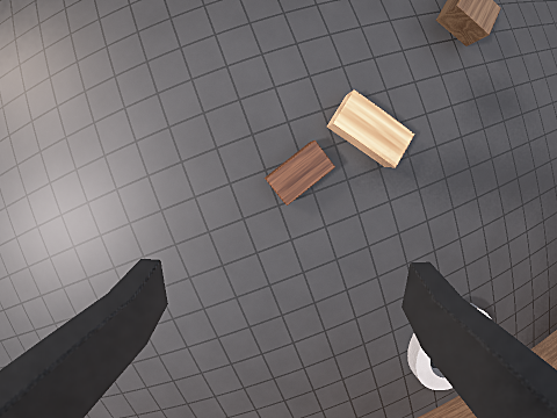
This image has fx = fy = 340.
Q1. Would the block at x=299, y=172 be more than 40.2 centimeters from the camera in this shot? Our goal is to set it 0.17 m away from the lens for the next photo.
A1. No

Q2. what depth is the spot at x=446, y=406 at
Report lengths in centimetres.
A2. Maybe 52.2 centimeters.

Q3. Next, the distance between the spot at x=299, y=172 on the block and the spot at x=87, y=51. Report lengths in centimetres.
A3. Close to 25.2 centimeters.

